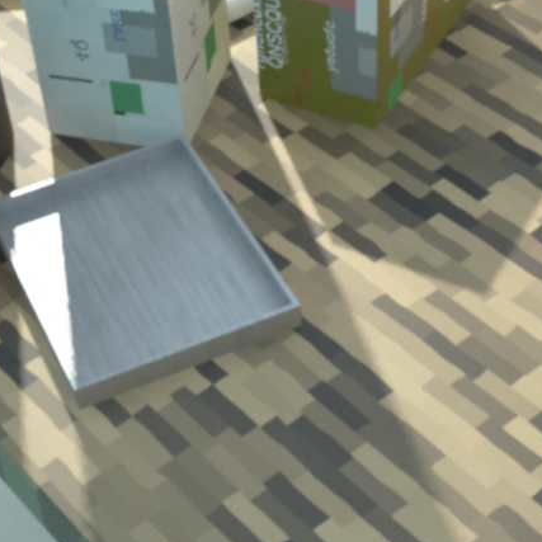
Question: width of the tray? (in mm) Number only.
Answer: 100

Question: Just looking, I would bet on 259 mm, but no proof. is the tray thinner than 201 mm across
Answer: Yep

